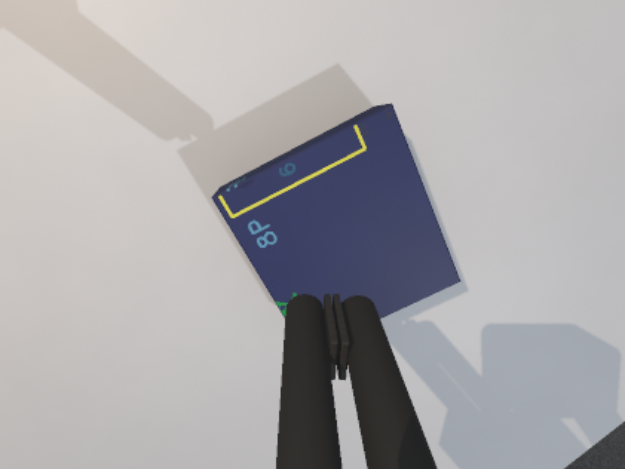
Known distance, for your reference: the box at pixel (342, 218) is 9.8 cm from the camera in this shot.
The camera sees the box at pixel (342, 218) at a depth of 9.8 cm.
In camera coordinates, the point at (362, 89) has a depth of 10.3 cm.
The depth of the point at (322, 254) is 10.1 cm.
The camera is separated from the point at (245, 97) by 9.9 cm.
